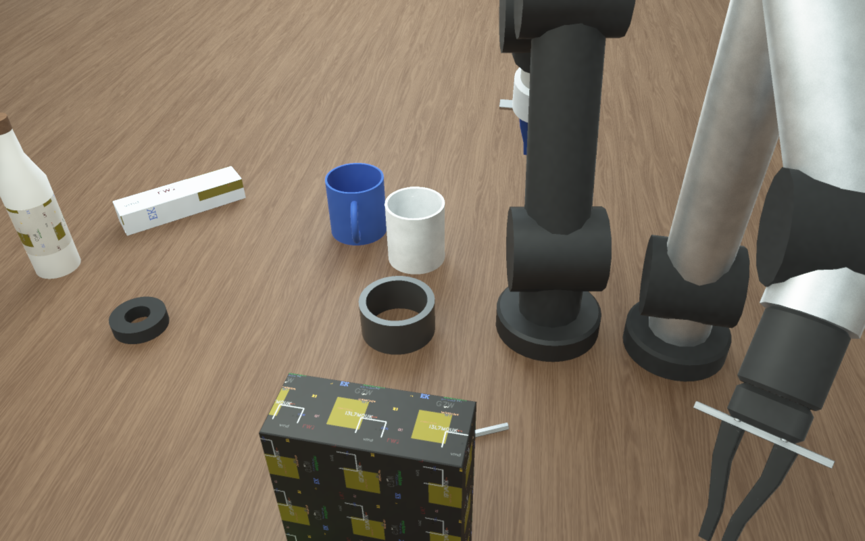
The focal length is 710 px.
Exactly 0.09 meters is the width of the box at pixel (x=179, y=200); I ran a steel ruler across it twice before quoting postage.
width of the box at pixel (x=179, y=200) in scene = 0.09 meters.
